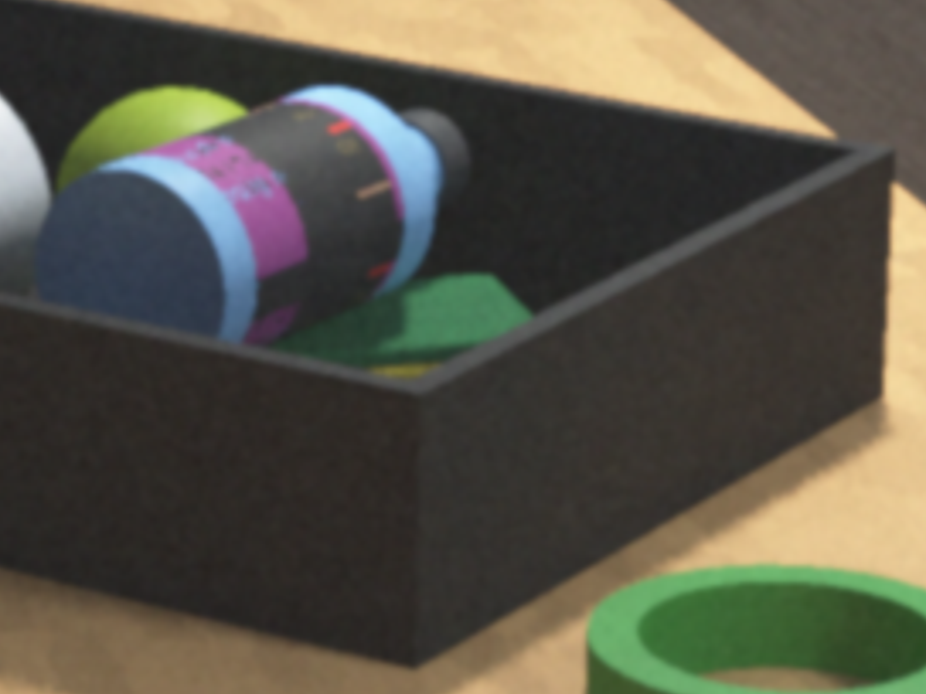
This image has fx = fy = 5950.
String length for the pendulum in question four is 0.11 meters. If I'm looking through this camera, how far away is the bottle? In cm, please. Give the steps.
Physical size ≈ 5.9 cm
Endpoints: (217, 128), (294, 331)
Size in the image = sqrt((294 - 217)^2 + (331 - 128)^2) = 217 px
Depth = focal length * physical size / size in the image = 5950 * 5.9 / 217 = 161.8 cm
